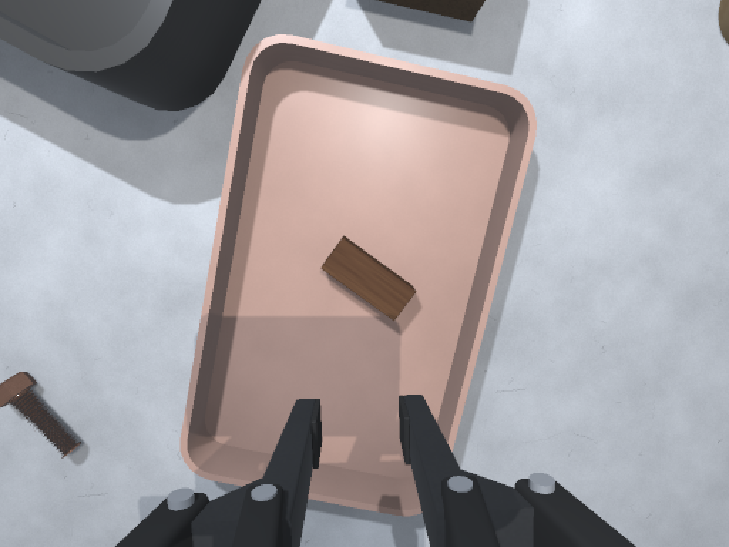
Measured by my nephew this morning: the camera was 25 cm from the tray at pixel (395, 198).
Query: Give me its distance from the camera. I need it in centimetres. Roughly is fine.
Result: 25 cm
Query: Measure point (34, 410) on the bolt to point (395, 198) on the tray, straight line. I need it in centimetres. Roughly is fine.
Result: around 23 cm
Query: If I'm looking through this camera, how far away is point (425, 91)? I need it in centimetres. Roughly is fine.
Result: around 24 cm
